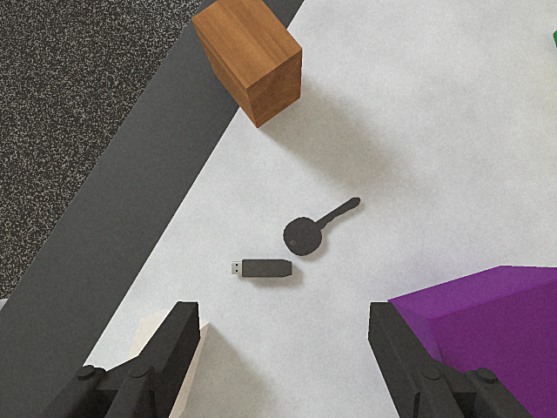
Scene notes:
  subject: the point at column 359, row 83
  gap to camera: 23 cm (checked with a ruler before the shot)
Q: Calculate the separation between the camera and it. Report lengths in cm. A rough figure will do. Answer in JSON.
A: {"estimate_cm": 23}
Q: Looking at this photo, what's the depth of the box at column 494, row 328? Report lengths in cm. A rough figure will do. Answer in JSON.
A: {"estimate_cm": 14}
